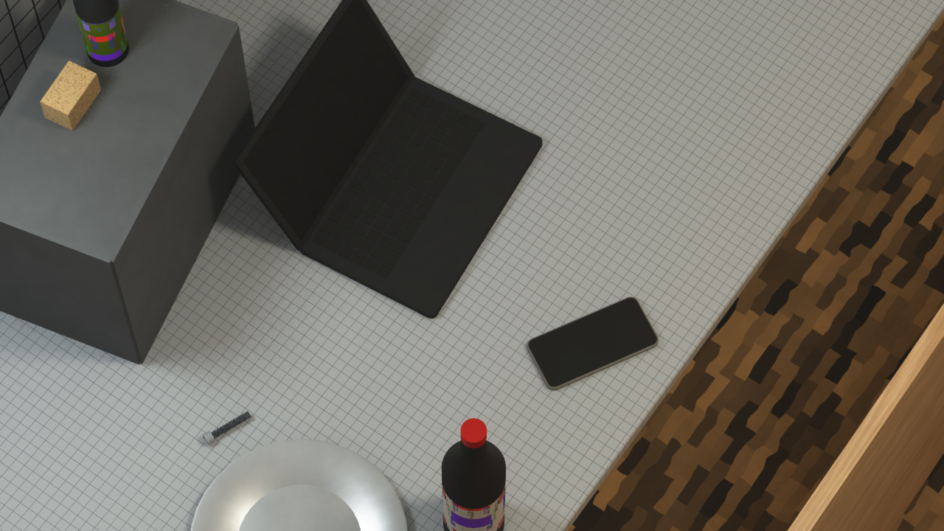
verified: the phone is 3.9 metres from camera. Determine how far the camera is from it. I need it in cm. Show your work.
Depth = 390.0 cm (as stated)
Answer: 390.0 cm
